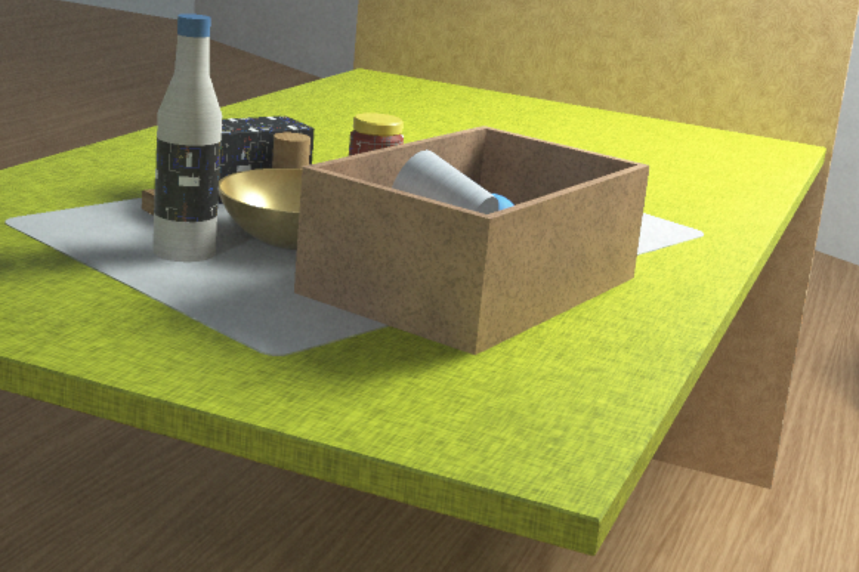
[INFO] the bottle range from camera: 1.23 m
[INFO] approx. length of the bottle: 0.23 m
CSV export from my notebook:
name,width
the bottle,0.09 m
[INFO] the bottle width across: 0.09 m
